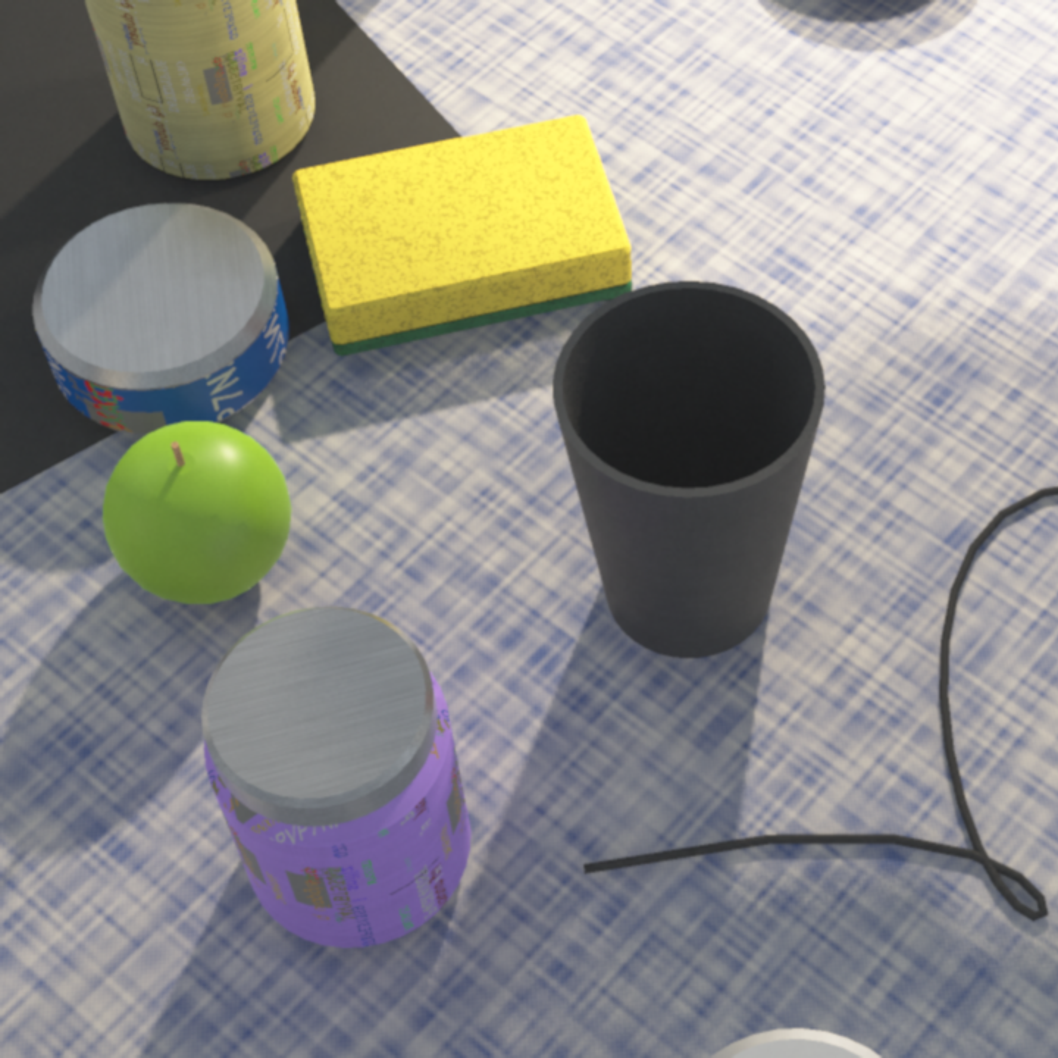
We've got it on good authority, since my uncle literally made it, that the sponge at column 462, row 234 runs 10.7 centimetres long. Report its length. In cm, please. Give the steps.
Real size ≈ 10.7 cm (given)
Answer: 10.7 cm
